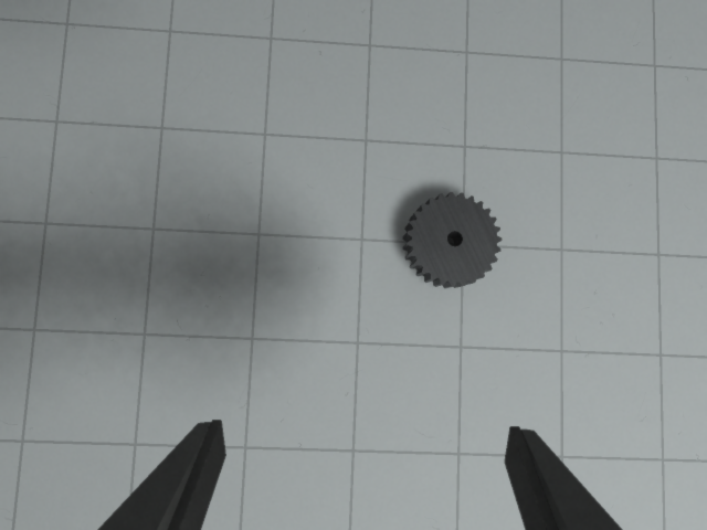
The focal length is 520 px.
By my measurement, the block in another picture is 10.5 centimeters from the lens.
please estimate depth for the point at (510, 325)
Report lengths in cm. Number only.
24.6

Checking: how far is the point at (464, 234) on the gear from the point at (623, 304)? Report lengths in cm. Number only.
8.8

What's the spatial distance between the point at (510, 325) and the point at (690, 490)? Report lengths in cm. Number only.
11.3

